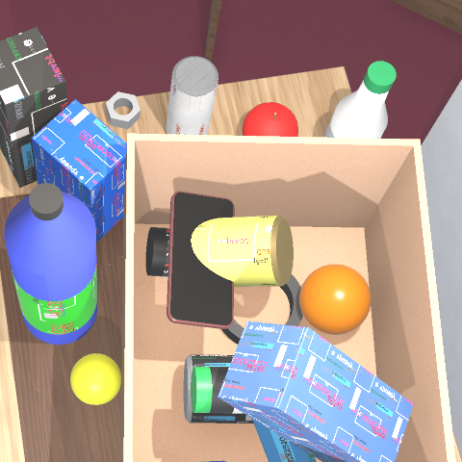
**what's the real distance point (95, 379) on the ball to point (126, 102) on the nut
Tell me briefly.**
Roughly 37.3cm.

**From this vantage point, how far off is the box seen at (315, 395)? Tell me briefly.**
Around 92.2cm.

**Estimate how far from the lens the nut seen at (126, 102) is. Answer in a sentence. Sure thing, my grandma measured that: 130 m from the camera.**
About 130.6cm, going by the photo. Is 130 m a typo?

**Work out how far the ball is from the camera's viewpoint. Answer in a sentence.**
That's 112cm.

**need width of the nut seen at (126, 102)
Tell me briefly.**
Around 4.2cm, I'd say.

